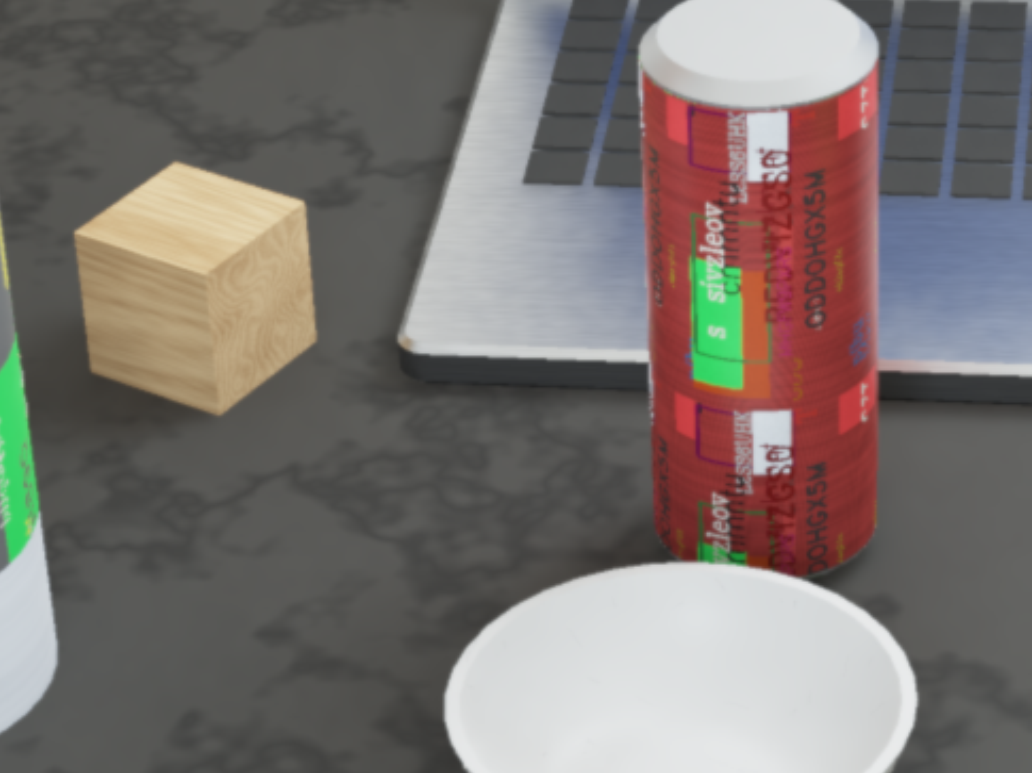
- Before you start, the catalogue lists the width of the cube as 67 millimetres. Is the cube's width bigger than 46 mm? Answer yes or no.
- yes
